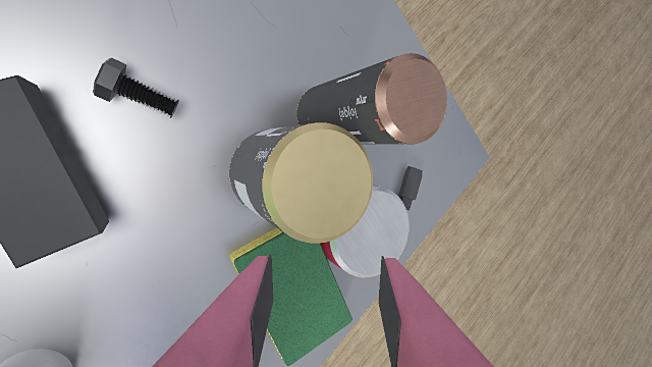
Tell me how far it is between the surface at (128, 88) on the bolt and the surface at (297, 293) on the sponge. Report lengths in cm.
21 cm
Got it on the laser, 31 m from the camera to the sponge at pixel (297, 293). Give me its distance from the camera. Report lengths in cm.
It looks closer to 31 cm, so I'd double-check that 31 m.
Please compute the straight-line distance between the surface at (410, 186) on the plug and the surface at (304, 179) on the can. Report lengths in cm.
Roughly 19 cm.
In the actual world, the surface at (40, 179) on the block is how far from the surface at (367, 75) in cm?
I get 20 cm.
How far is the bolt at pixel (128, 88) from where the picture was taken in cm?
The depth is 25 cm.
